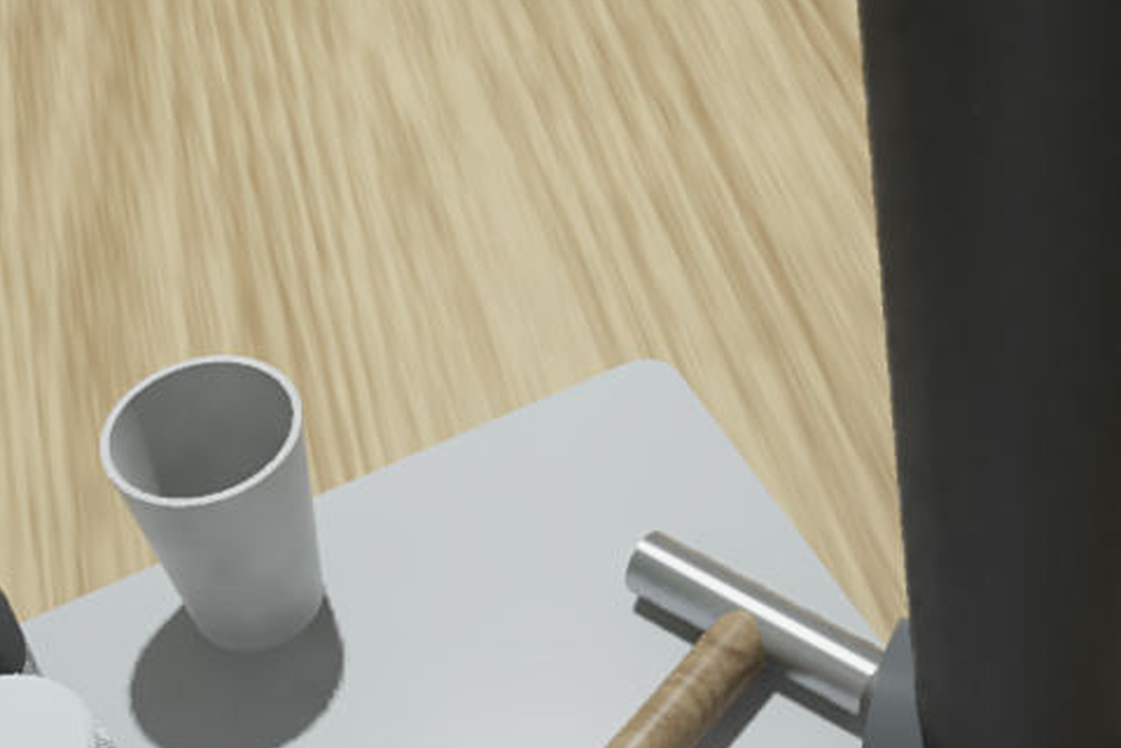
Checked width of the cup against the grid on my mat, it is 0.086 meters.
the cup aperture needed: 0.086 meters
